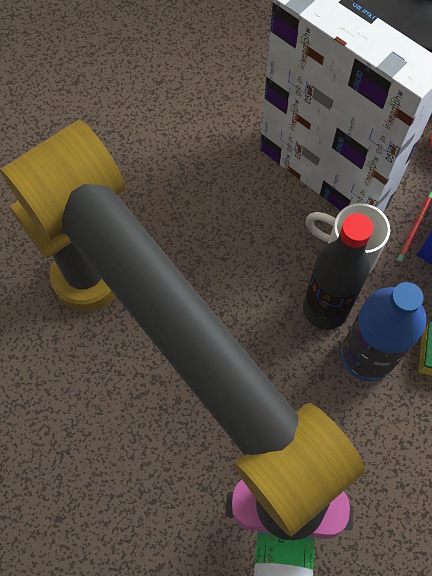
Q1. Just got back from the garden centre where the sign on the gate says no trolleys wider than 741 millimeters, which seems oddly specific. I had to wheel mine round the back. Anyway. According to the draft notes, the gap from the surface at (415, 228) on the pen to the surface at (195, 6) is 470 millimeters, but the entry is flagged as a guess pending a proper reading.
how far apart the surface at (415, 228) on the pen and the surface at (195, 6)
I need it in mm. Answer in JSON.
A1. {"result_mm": 495}

